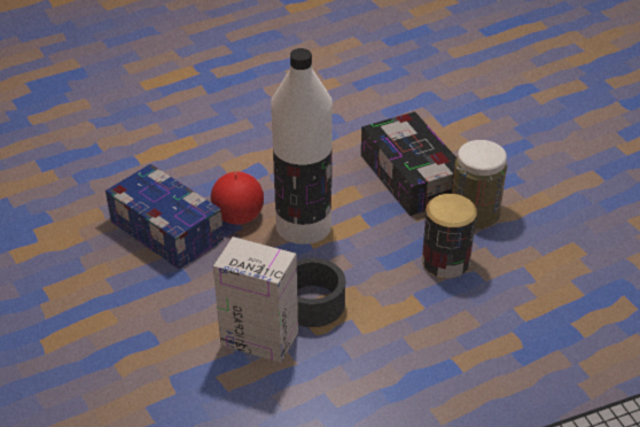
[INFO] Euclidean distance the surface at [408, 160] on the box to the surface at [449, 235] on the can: 0.22 m
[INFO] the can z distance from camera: 1.59 m
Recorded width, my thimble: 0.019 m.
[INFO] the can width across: 0.07 m
